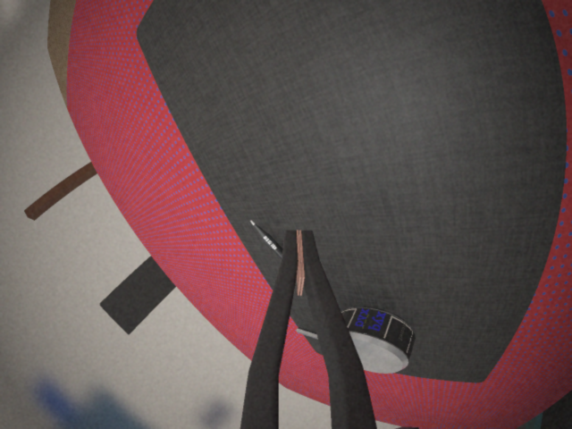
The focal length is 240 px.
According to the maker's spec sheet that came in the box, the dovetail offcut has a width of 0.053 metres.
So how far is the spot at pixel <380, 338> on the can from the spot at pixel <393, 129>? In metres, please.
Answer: roughly 0.155 metres
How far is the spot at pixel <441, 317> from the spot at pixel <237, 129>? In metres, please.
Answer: Approximately 0.218 metres.
